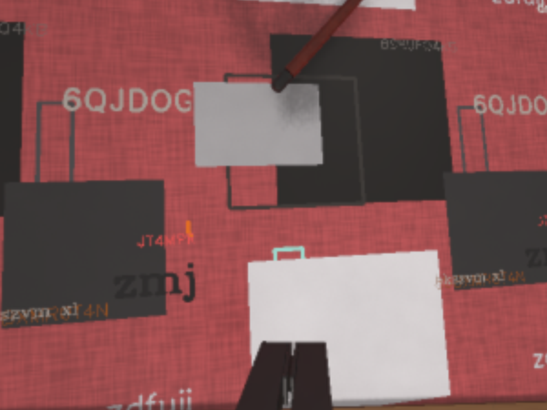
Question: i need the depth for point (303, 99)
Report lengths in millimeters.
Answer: ~223 mm

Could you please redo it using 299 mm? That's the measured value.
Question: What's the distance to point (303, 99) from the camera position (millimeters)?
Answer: 299 mm

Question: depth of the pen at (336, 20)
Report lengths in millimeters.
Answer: ~298 mm

